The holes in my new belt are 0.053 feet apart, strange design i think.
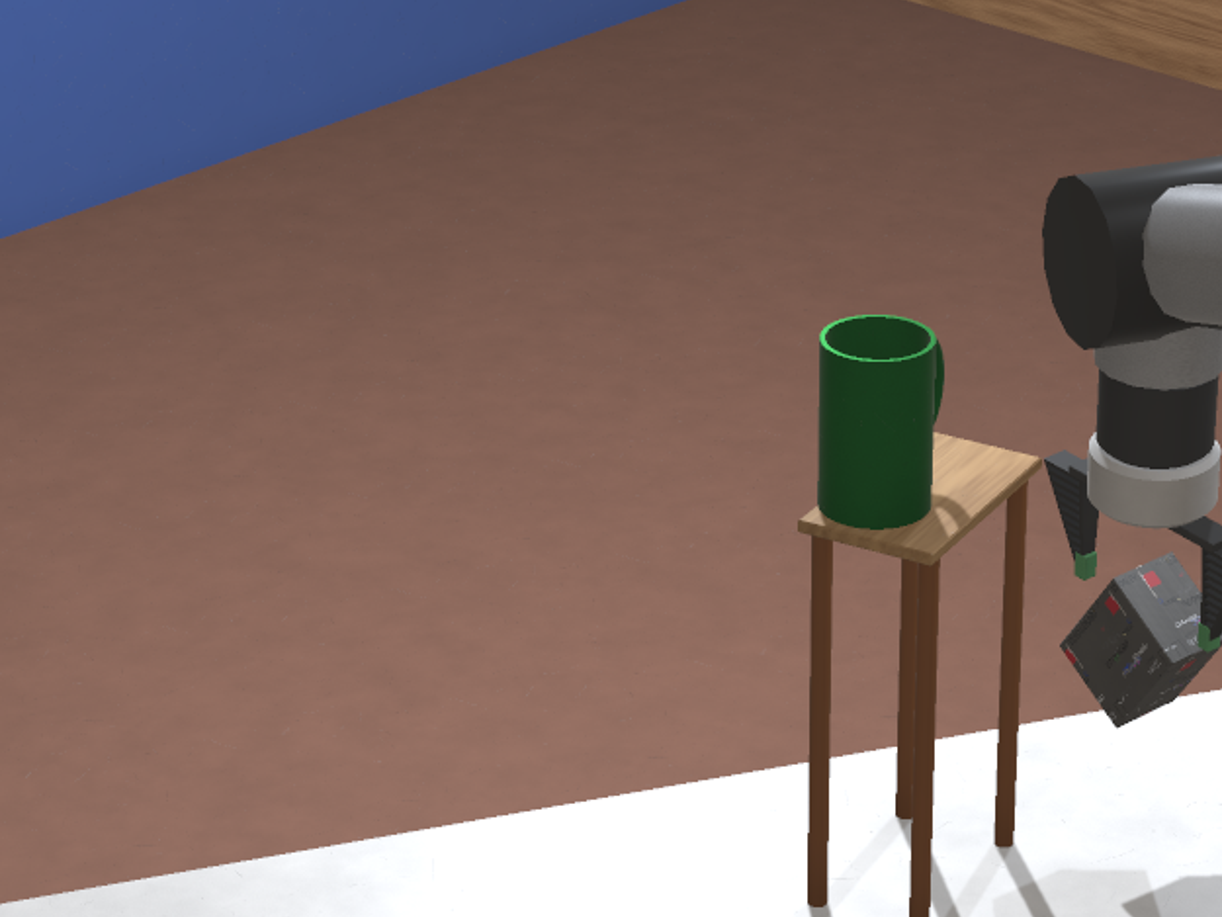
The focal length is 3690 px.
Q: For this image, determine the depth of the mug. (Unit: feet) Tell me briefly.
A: I'd estimate 6.7 feet.
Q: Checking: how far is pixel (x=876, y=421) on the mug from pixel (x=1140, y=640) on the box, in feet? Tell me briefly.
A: Looks like 0.9 feet.
